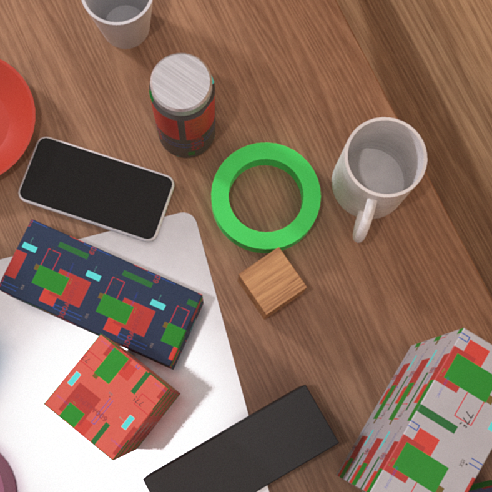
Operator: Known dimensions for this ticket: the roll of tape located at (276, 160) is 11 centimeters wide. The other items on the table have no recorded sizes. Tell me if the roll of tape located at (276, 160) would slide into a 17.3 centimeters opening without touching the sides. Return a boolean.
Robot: true
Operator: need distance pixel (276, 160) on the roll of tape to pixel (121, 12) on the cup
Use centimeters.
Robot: It comes to 23.6 centimeters.
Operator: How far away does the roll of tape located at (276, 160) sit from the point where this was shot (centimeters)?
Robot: 92.1 centimeters from the camera.
